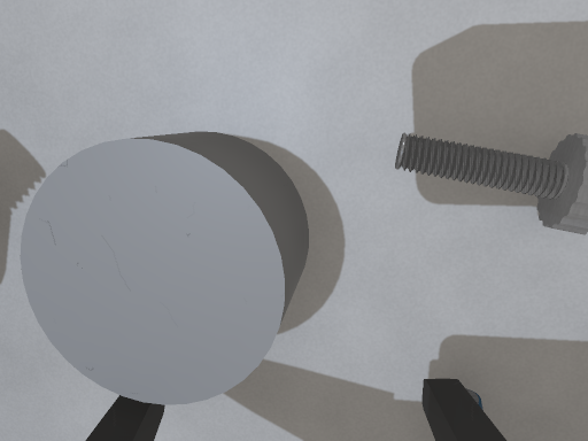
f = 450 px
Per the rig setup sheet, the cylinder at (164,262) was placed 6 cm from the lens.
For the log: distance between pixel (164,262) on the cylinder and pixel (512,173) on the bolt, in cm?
5 cm.

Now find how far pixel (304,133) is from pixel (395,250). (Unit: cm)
2.6 cm.

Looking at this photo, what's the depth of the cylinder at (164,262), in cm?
6 cm.

